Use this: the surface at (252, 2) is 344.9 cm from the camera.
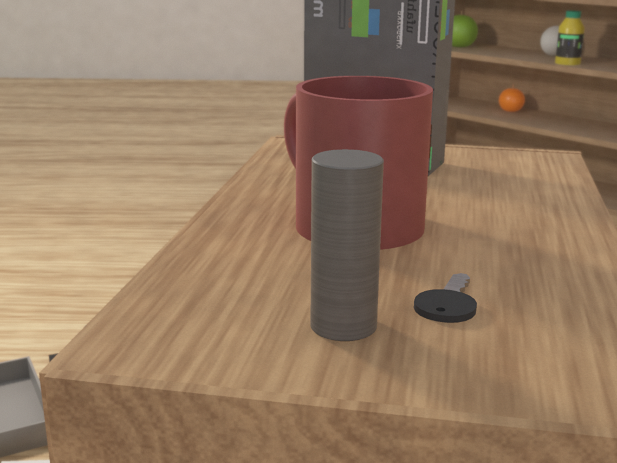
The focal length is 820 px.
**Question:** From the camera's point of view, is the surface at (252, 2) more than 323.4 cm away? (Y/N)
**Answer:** Y

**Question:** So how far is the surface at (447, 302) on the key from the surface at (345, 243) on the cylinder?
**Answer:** About 7.5 cm

